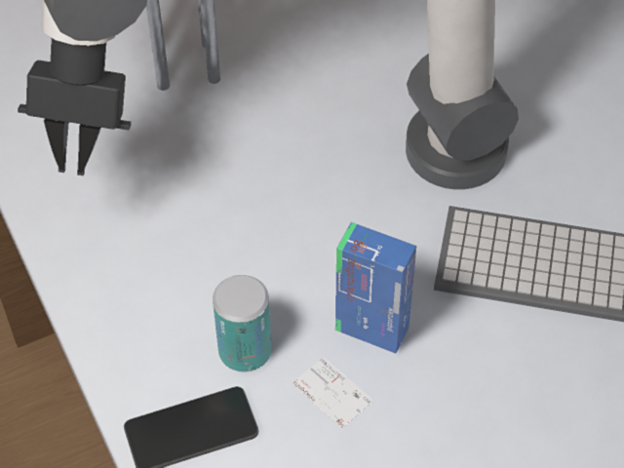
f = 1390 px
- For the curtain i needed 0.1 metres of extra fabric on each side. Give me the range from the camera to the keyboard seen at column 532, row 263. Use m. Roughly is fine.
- about 1.8 metres
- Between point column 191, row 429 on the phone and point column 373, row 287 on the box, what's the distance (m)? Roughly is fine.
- about 0.3 metres
